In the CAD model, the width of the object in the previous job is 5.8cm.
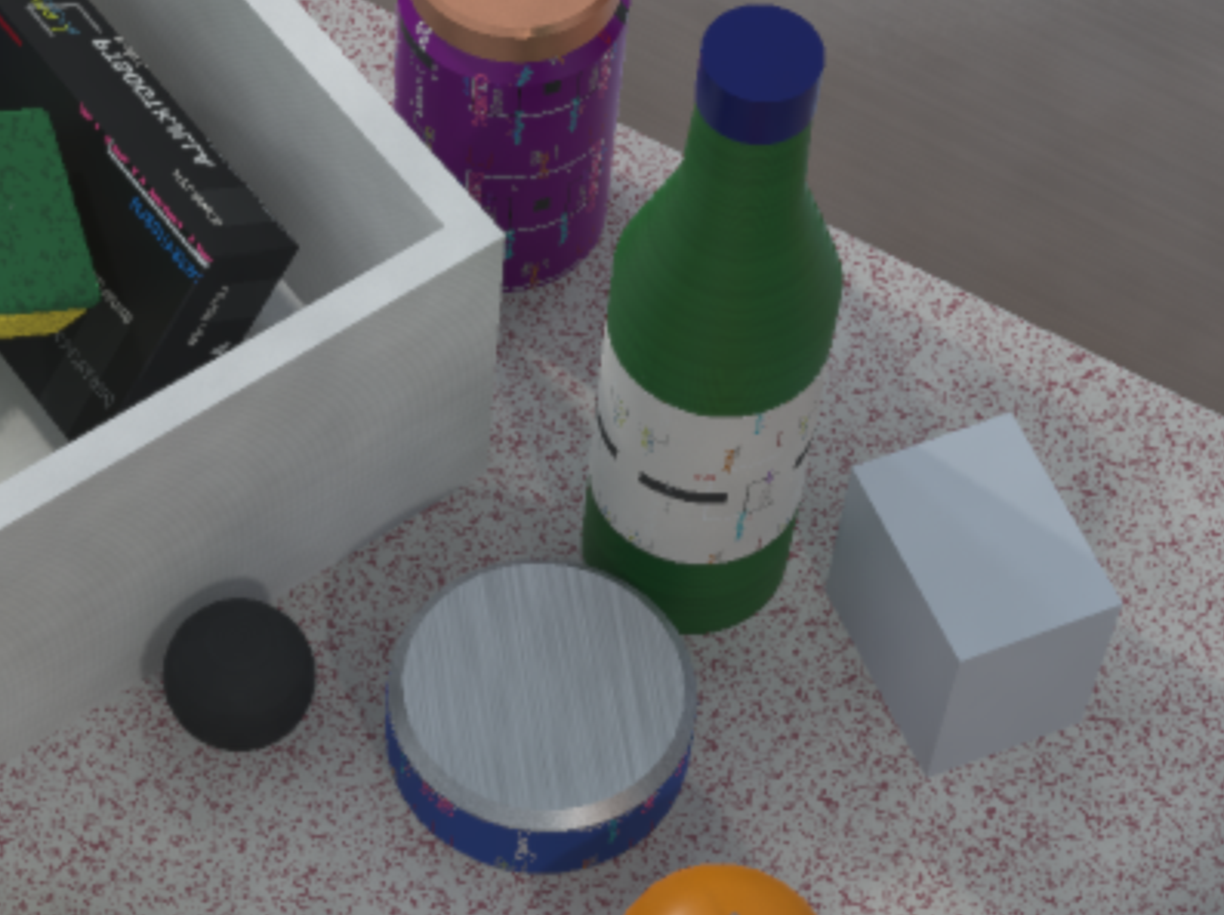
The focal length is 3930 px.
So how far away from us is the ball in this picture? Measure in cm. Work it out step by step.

Physical size ≈ 4.1 cm
Opposite edges: (164, 674), (312, 674)
Size in the image = 312 − 164 = 148 px
Distance = focal length × physical size ÷ size in the image = 3930 × 4.1 ÷ 148 = 108.9 cm
